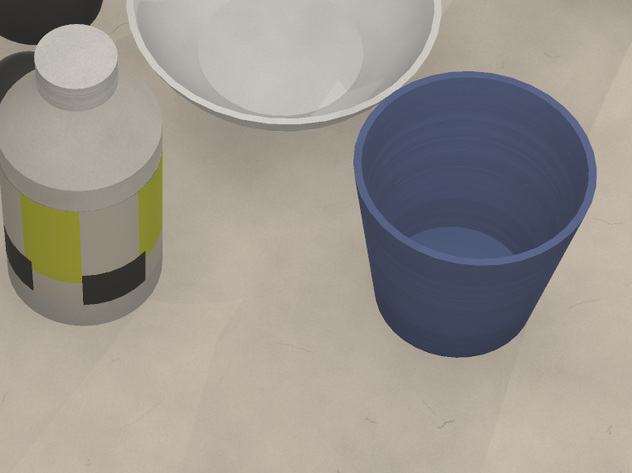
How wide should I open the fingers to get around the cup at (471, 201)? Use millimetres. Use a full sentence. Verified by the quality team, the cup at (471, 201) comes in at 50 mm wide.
Edge to edge, the cup at (471, 201) spans 50 mm.
